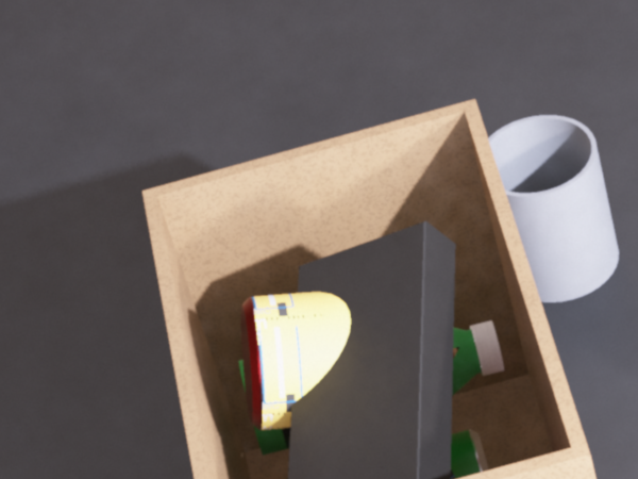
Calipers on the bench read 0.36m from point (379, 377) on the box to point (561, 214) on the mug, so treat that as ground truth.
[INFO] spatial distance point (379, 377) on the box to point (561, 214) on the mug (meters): 0.36
